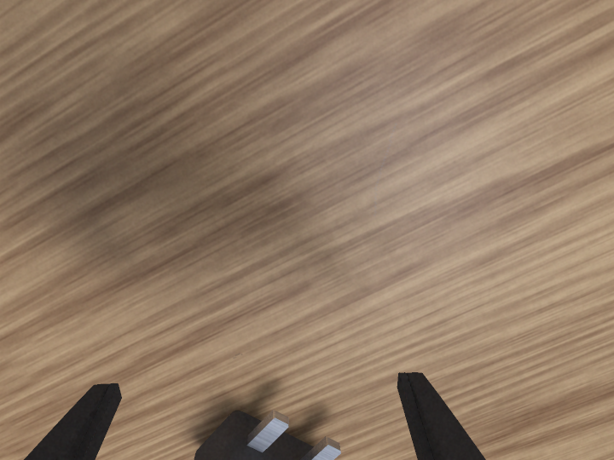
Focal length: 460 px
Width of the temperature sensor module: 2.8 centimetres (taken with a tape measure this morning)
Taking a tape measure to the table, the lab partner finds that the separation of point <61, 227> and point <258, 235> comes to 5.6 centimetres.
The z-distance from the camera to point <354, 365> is 15.7 centimetres.
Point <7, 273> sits 13.7 centimetres from the camera.
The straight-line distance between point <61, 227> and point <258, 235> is 5.6 centimetres.
